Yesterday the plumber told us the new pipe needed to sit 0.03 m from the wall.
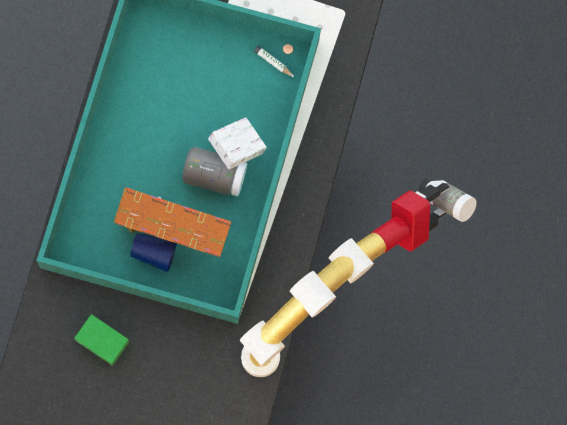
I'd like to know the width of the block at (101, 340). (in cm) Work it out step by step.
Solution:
Distance from the camera ≈ 330.4 cm
Edge pixels: (93, 352), (110, 327)
Size in pixels = √((110 - 93)² + (352 - 327)²) = 30 px
Focal length ≈ 1730 px
Physical size = distance from the camera × size in pixels / focal length = 330.4 × 30 / 1730 = 5.7 cm
